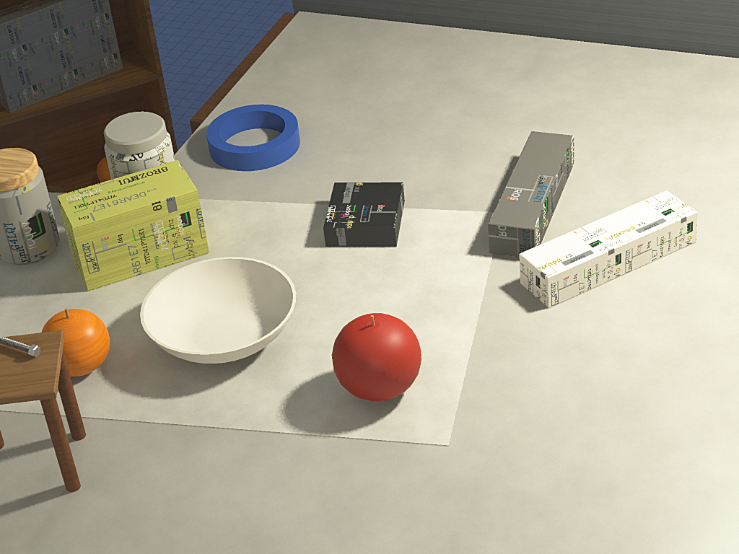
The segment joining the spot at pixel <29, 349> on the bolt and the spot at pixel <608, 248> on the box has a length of 0.56 m.
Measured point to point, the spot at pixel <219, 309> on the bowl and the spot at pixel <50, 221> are 0.22 m apart.
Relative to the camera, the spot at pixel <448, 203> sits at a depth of 1.62 m.
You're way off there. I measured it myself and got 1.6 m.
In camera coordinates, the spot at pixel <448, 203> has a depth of 1.6 m.
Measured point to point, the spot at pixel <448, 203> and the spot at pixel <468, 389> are 0.3 m apart.
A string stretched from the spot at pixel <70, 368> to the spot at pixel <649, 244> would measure 0.56 m.
